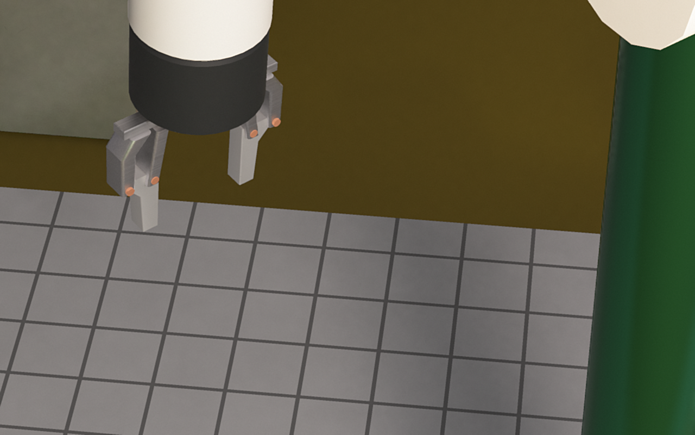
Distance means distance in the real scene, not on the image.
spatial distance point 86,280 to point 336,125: 114 cm
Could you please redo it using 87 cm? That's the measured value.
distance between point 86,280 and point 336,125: 87 cm
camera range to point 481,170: 196 cm
